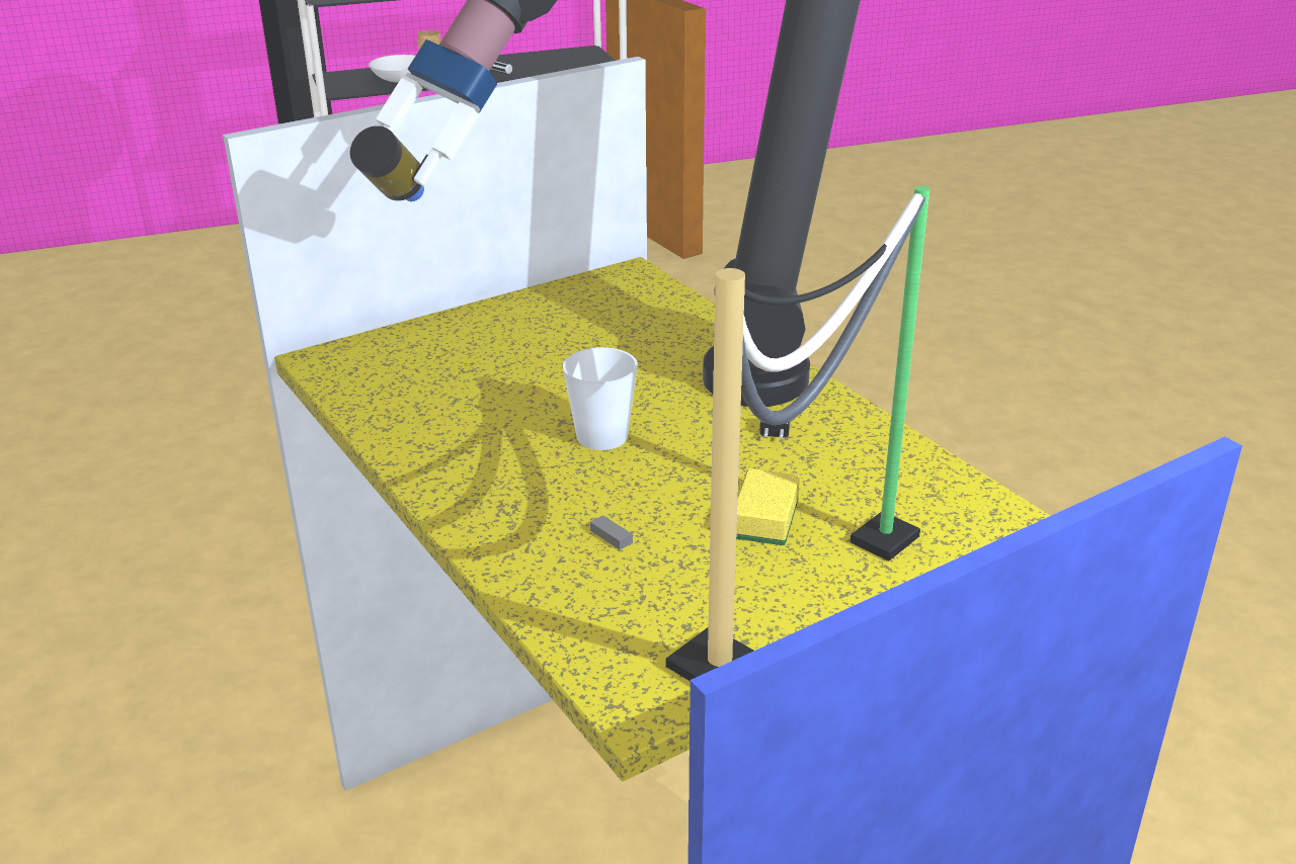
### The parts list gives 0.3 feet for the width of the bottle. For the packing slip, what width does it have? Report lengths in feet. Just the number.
0.3

